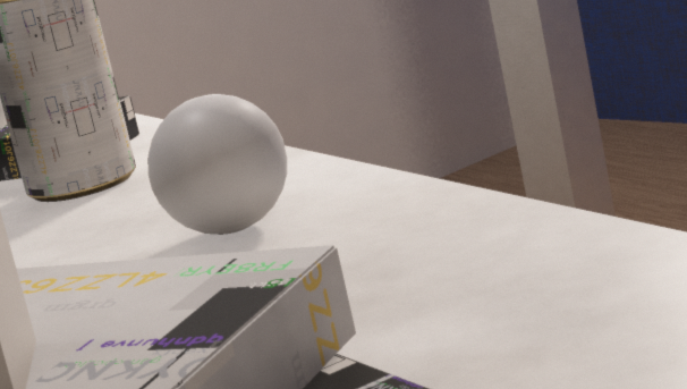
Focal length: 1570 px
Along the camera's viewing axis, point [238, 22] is 392.6 centimeters out.
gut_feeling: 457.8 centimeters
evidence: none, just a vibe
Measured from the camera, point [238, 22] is 392.6 centimeters away.
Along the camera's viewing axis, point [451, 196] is 73 centimeters out.
